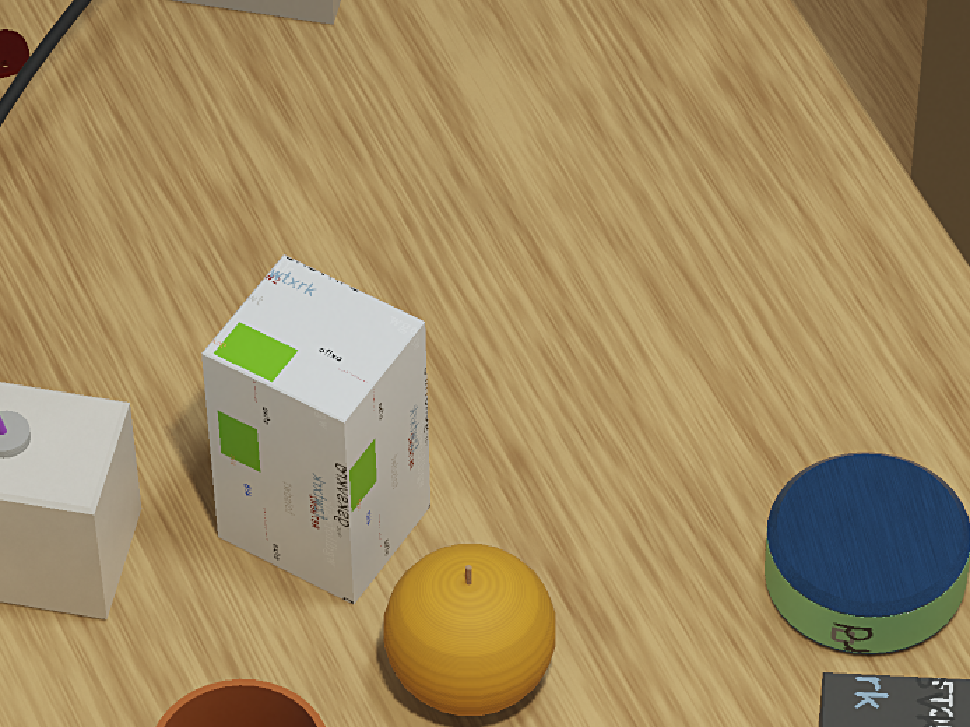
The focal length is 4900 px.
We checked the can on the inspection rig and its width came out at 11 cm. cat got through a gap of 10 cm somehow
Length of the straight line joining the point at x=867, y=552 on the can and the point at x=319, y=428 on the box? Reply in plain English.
It comes to 31 cm.
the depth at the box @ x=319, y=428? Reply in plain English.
258 cm from the camera.
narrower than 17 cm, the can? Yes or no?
Yes.
